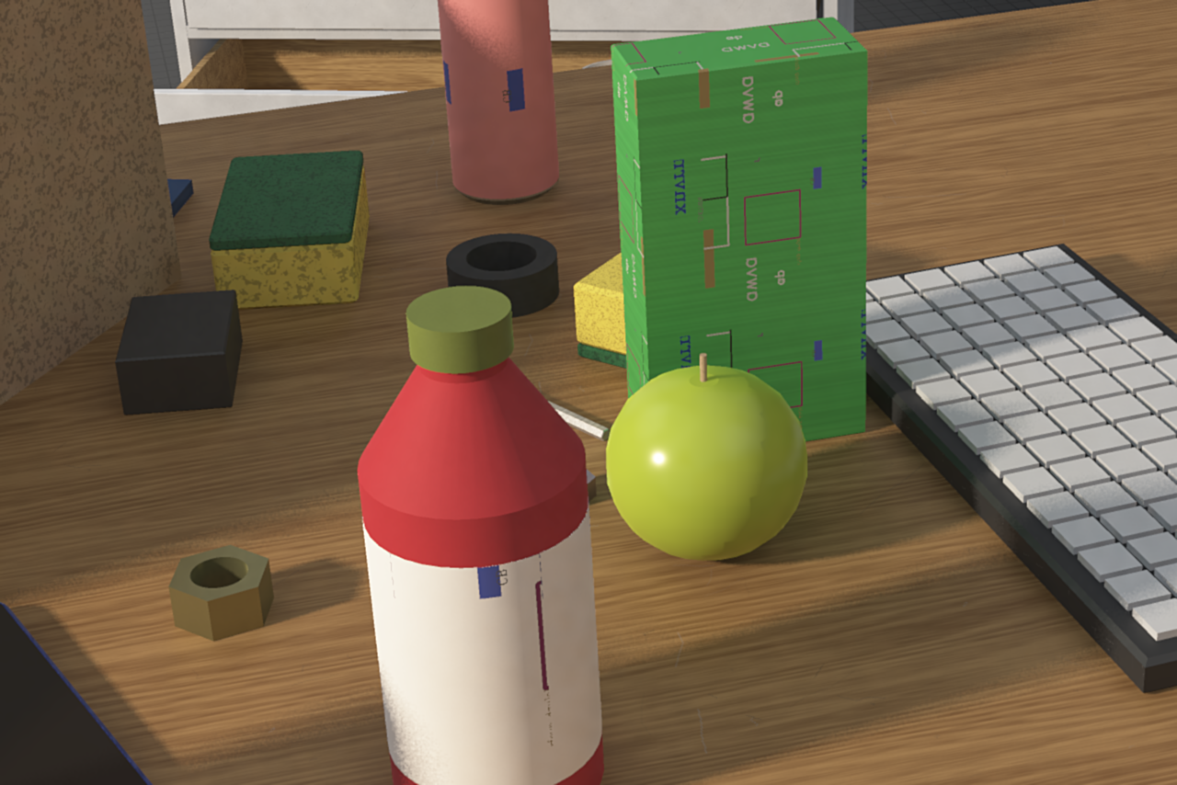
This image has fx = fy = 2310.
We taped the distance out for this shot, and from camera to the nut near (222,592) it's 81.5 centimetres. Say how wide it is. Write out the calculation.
Distance from the camera = 81.5 cm, as given
Edges: (171, 601), (271, 585)
Size in the image = √((271 − 171)² + (601 − 585)²) = 101 px
True size = distance from the camera × size in the image / focal length = 81.5 × 101 / 2310 = 3.6 cm
